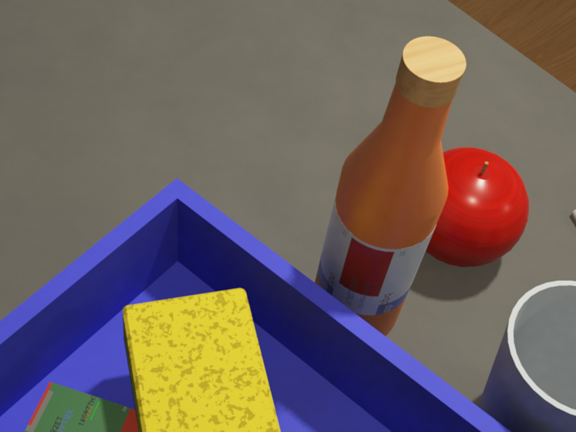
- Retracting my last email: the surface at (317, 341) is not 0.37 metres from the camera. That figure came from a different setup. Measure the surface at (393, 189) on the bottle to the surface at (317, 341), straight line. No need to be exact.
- 0.13 metres
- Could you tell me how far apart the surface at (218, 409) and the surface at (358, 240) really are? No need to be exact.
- 0.12 metres
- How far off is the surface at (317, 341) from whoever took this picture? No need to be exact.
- 0.53 metres
